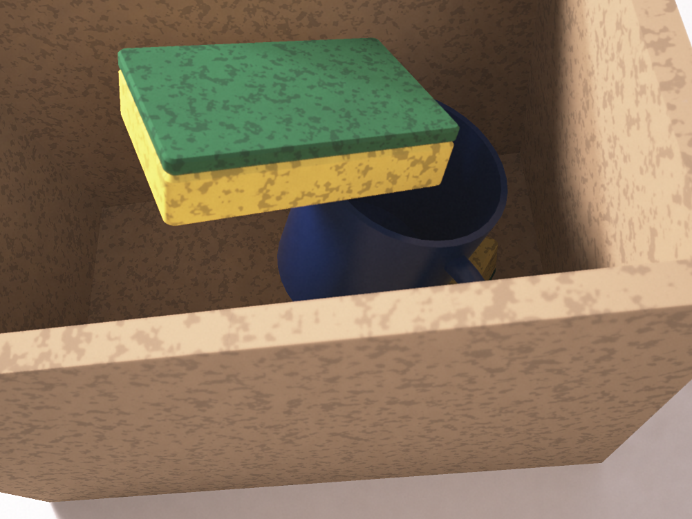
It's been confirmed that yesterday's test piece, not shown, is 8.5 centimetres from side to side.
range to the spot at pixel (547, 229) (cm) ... 36
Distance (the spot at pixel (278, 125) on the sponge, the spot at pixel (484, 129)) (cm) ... 21
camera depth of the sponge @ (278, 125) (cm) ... 22
